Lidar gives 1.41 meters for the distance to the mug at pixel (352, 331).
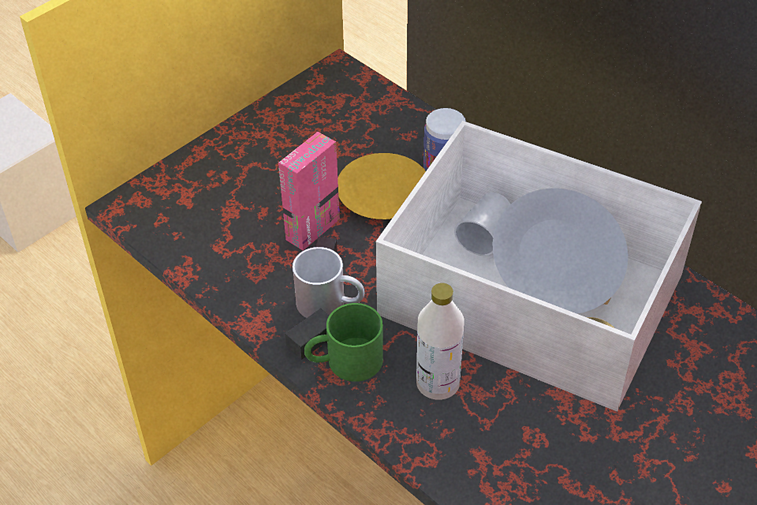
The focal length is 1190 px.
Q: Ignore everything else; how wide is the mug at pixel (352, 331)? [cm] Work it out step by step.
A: Distance = 141.0 cm, as given
Edges: (326, 325), (383, 357)
Size in pixels = √((383 - 326)² + (357 - 325)²) = 65 px
Real size = distance · size in pixels / focal length = 141.0 · 65 / 1190 = 7.7 cm
